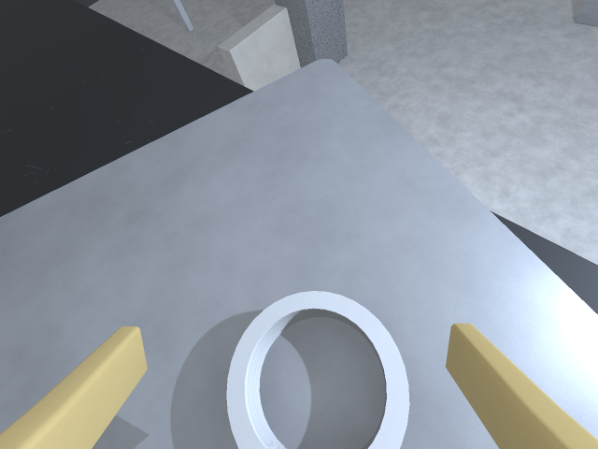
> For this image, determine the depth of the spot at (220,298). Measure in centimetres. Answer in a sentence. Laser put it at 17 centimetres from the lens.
Relative to the camera, the spot at (220,298) sits at a depth of 17 centimetres.
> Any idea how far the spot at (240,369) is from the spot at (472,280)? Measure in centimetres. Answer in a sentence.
In the real scene, the spot at (240,369) and the spot at (472,280) are separated by 12 centimetres, point to point.
